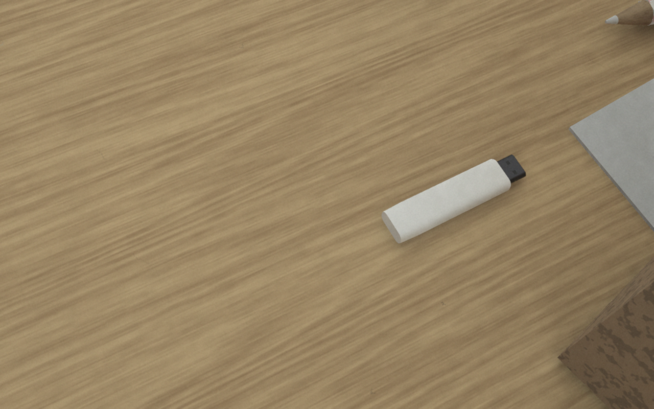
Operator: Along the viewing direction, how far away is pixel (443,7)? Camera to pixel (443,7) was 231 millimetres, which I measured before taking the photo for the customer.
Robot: The stated value is 231 millimetres.
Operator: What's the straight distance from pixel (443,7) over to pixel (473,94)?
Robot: I get 26 millimetres.
